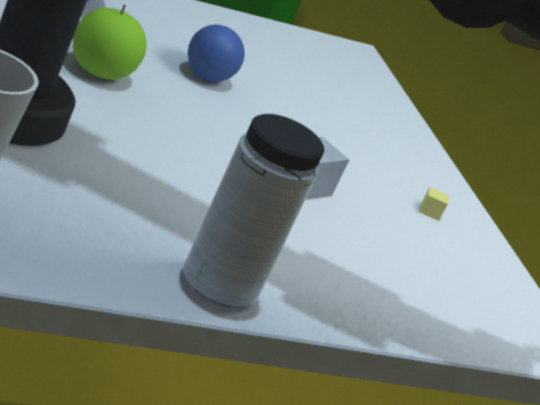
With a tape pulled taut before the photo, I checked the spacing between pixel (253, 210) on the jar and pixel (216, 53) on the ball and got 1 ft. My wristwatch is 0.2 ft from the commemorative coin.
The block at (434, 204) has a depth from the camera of 3.9 ft.
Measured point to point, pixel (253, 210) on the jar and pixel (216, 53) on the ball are 1 ft apart.
